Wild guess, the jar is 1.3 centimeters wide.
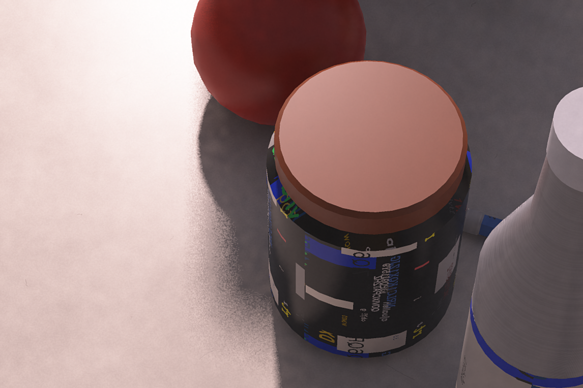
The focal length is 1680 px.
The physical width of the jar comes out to 8 centimeters.
